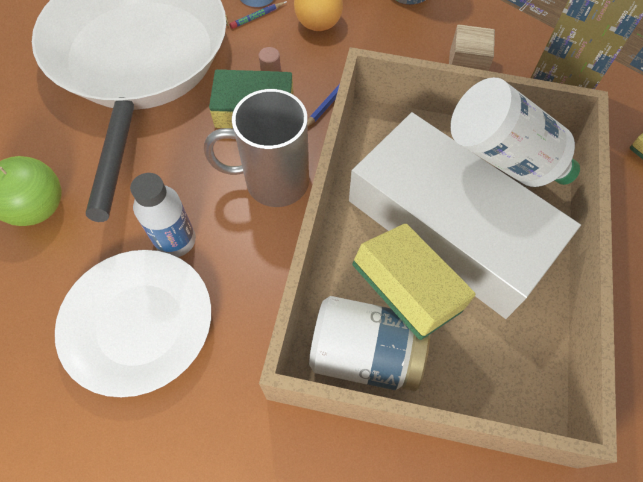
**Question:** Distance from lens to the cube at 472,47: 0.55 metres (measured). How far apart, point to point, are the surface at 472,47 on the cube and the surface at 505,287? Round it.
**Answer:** around 0.27 metres

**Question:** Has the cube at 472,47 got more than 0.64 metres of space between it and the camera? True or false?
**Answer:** false

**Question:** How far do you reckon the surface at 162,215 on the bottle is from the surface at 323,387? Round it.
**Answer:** around 0.18 metres

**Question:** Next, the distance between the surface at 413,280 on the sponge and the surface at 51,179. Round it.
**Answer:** around 0.33 metres

